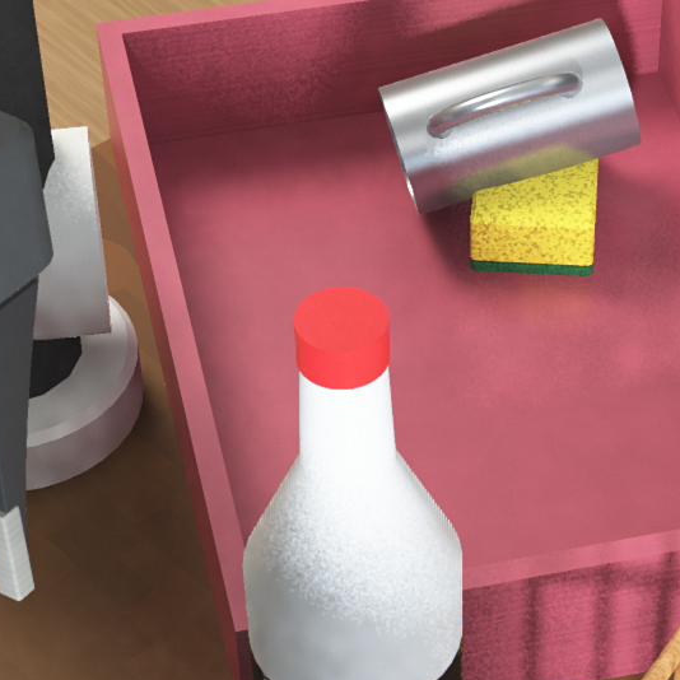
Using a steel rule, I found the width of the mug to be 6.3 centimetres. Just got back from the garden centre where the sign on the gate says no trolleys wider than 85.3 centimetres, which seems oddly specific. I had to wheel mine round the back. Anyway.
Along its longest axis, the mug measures 11.5 centimetres.
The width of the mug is 6.3 centimetres.
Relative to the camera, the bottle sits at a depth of 89 centimetres.
